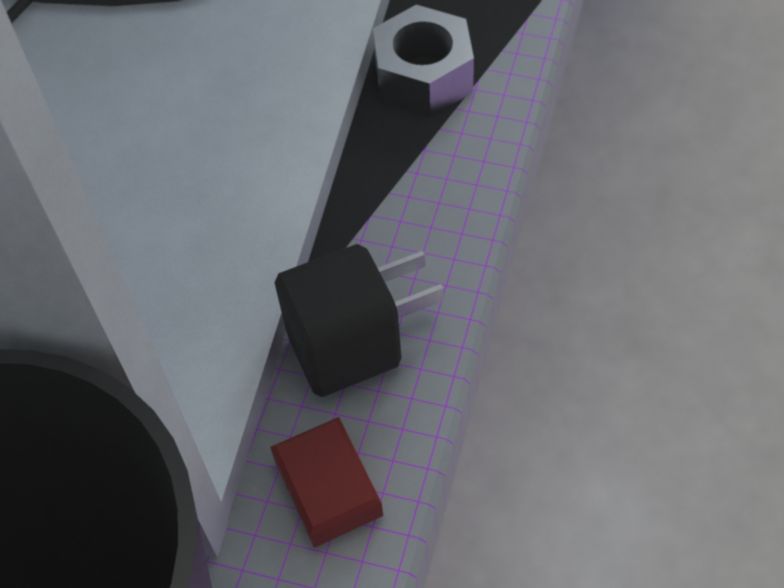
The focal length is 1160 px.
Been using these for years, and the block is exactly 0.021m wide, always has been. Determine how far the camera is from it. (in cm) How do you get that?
True size ≈ 2.1 cm (as stated)
Endpoints: (291, 497), (362, 465)
Size in pixels = √((362 - 291)² + (497 - 465)²) = 78 px
Distance from the camera = focal length · true size / size in pixels = 1160 · 2.1 / 78 = 31.2 cm
